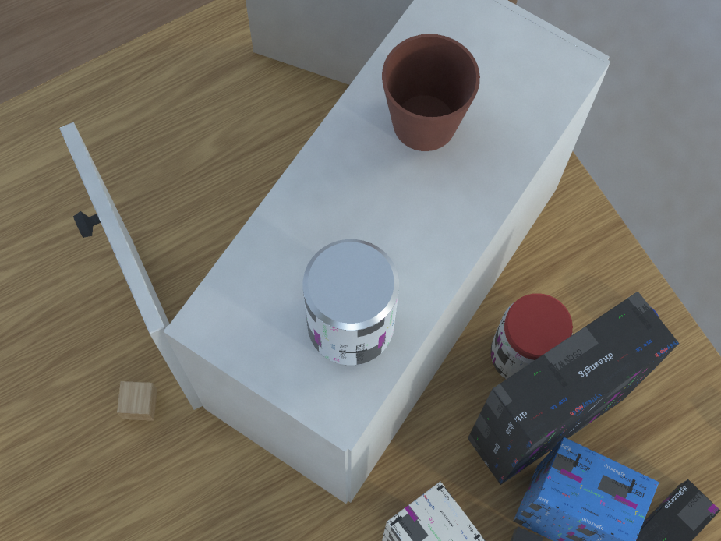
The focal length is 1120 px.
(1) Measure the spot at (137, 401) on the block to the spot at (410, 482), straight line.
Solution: Approx. 30.5cm.
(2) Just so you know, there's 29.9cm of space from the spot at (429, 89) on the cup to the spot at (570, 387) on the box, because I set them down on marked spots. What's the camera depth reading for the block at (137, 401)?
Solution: Approx. 119.5cm.
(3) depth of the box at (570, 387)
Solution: Approx. 100.8cm.
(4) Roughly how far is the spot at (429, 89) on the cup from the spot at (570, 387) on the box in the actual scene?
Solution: 29.9cm.
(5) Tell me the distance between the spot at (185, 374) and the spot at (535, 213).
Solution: Approx. 43cm.
